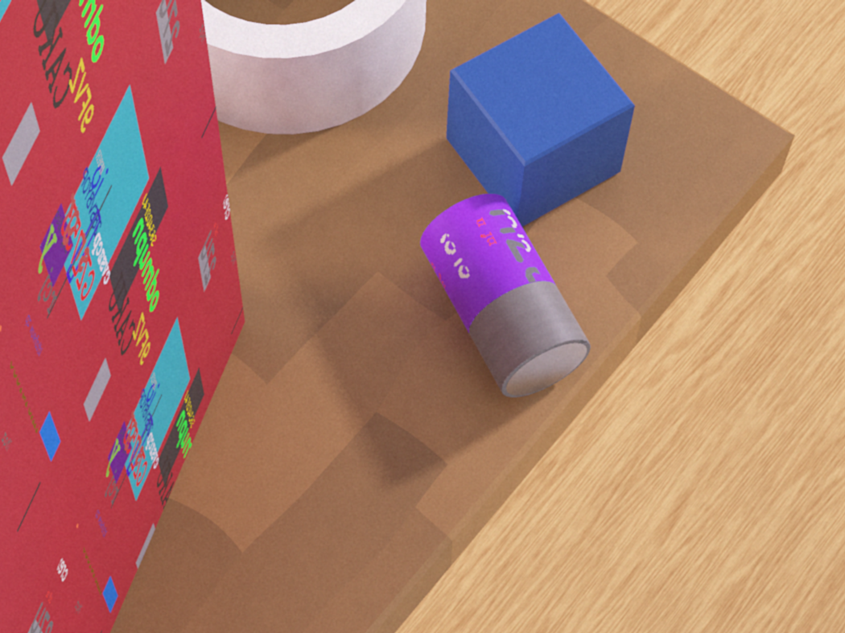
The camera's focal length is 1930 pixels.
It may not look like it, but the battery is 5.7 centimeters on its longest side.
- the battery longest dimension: 5.7 centimeters.
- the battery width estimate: 2.7 centimeters.
